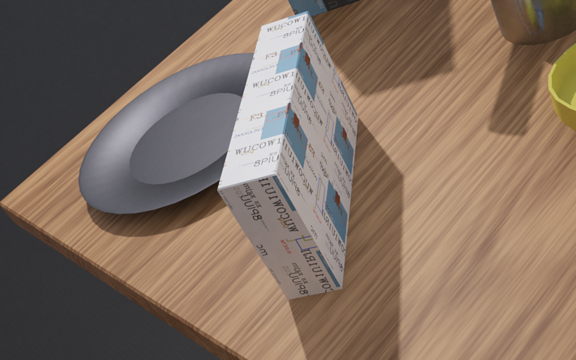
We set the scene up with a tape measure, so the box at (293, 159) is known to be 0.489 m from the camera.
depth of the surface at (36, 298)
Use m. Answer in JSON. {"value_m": 1.754}
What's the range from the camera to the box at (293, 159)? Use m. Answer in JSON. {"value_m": 0.489}
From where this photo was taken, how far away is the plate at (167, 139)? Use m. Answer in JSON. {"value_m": 0.733}
